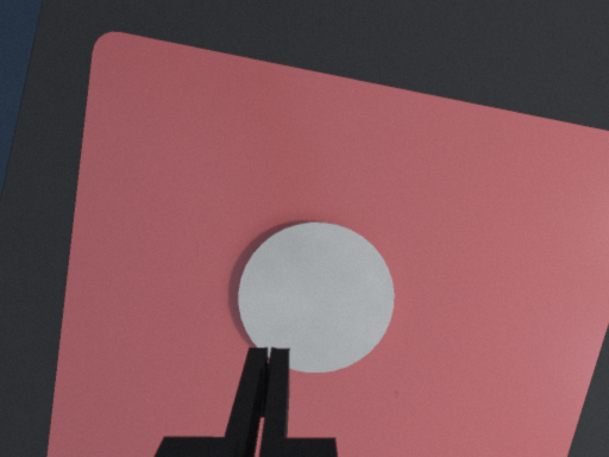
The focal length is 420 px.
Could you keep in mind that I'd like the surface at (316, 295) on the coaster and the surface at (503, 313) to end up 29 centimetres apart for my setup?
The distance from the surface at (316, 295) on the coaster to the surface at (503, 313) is 10.7 centimetres.
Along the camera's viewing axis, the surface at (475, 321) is 24 centimetres out.
